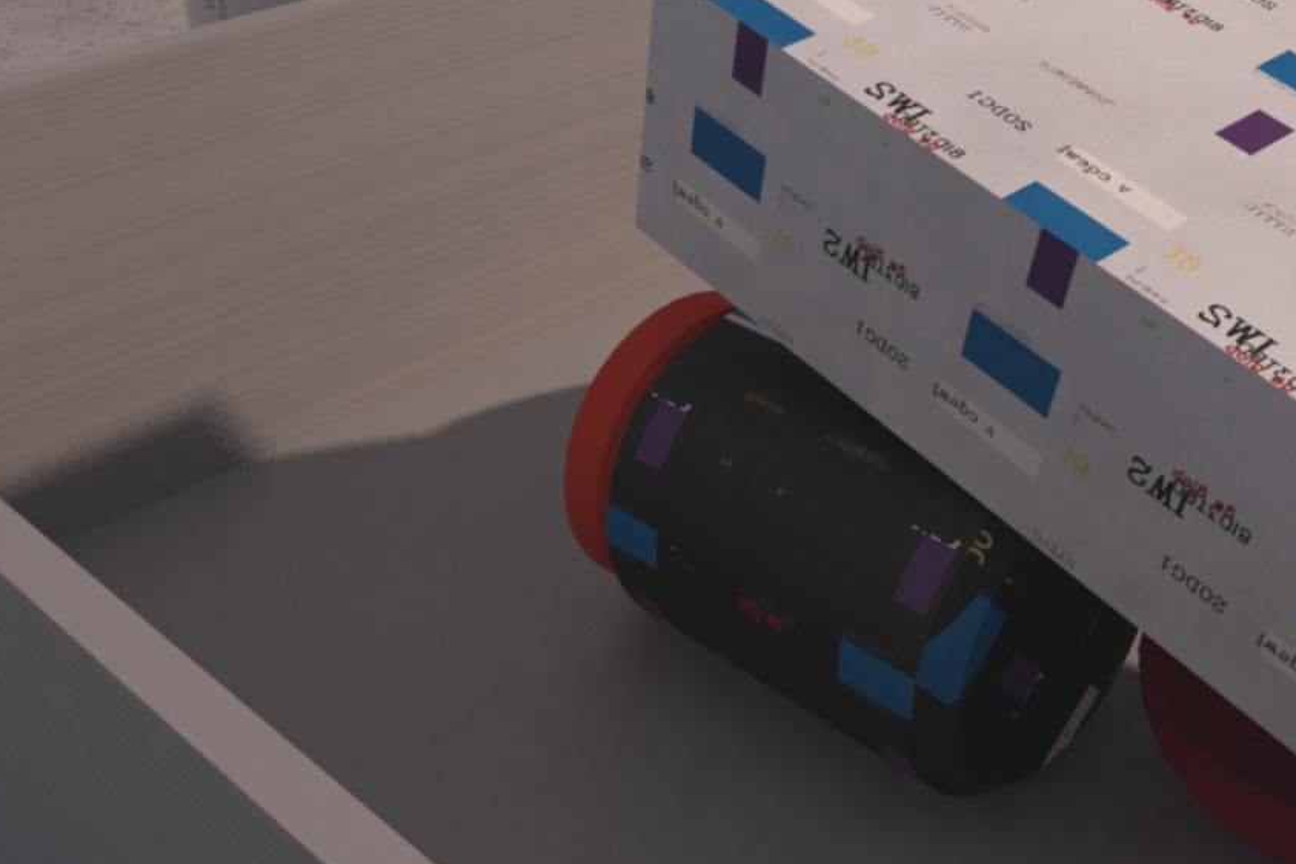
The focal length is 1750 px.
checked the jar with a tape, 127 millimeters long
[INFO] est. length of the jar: 127 millimeters.
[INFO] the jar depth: 337 millimeters.
